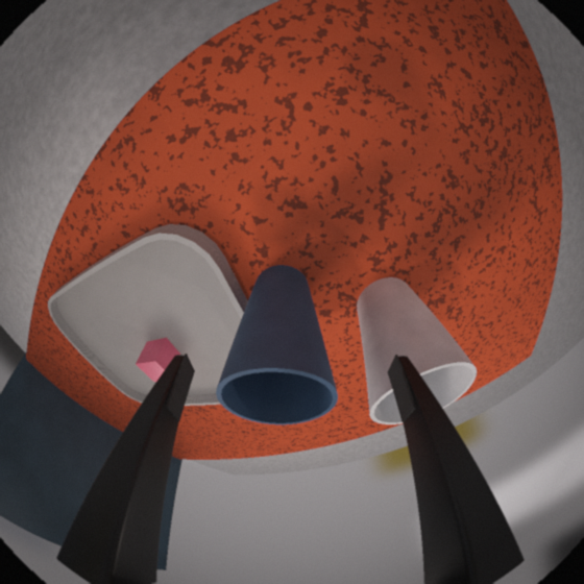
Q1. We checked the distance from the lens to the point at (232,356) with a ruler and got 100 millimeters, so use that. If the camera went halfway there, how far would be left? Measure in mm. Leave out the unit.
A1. 50

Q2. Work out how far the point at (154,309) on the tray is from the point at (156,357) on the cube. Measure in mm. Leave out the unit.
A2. 44

